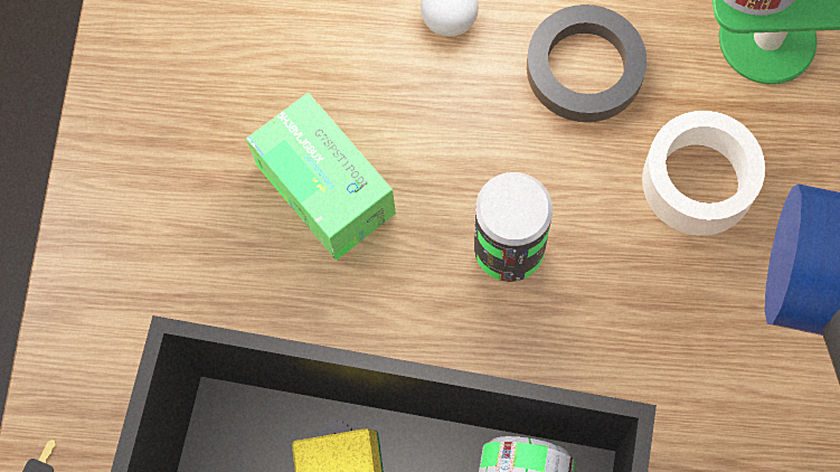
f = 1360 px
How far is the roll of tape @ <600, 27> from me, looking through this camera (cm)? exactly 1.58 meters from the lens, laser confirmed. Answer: 158 cm, going by the figure you gave.
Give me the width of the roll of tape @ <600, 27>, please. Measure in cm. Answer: 14 cm
